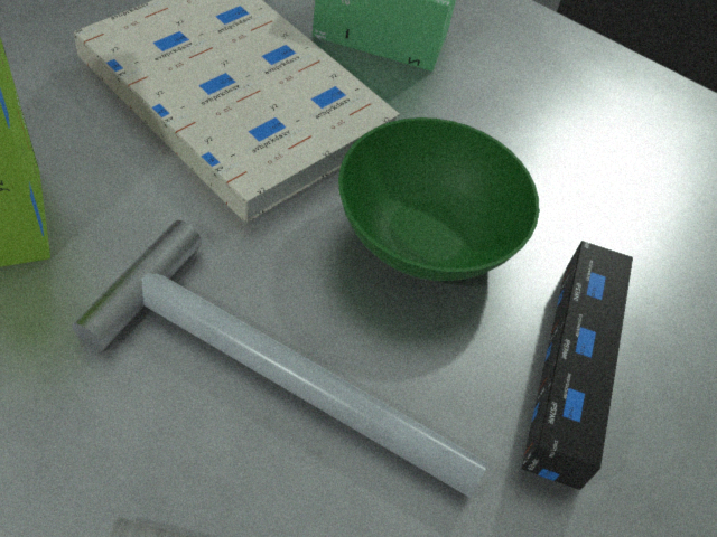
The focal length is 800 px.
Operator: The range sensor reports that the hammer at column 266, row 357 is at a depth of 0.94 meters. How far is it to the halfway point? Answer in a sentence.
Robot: That comes to 0.47 meters.
